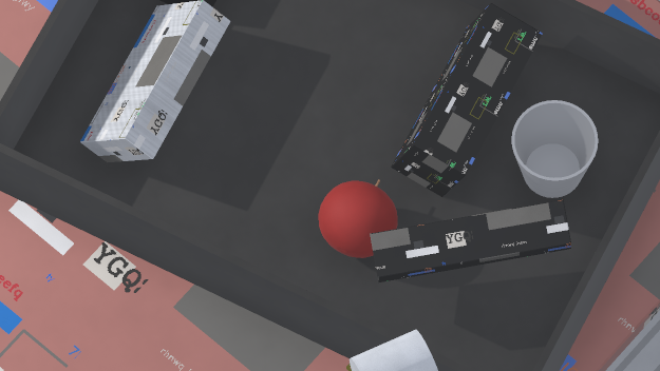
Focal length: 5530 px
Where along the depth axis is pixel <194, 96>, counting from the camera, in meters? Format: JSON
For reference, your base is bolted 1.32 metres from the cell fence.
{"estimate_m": 5.58}
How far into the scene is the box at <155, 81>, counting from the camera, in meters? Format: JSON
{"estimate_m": 5.48}
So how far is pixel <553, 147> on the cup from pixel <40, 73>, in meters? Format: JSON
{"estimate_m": 0.52}
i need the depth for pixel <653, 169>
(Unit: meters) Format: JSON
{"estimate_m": 5.45}
